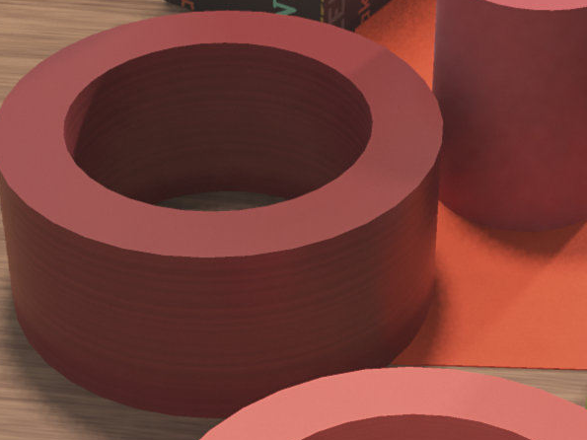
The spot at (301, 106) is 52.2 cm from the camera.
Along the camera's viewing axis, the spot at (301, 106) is 52.2 cm out.
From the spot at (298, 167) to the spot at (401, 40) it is 11 cm.
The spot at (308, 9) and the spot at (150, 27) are 10.1 cm apart.
